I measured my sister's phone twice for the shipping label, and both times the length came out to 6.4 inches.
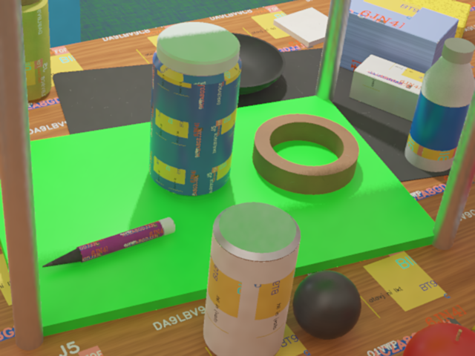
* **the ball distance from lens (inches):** 28
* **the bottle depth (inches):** 35.4
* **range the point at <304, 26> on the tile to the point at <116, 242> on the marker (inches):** 19.7
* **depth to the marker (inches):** 30.8
